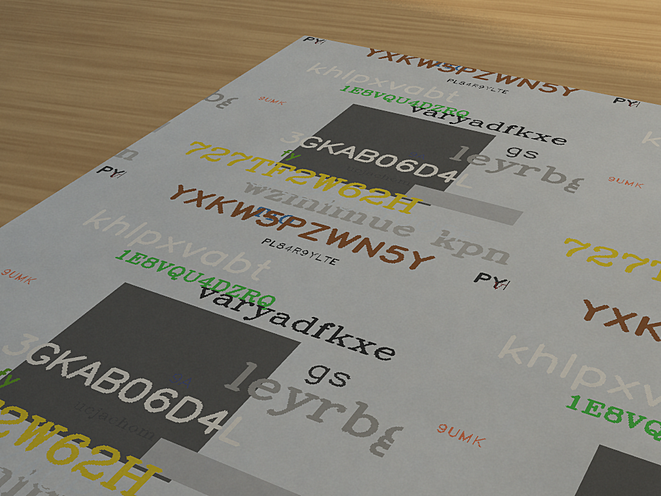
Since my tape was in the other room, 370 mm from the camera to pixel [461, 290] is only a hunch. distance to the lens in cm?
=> 27.6
